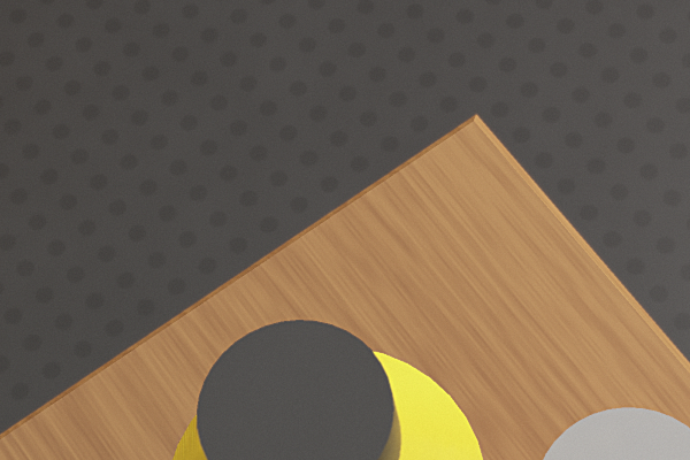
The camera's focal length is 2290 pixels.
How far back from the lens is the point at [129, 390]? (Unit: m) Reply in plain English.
Somewhere near 0.483 metres.

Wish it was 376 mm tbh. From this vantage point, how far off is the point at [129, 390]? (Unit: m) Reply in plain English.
Somewhere near 0.483 metres.

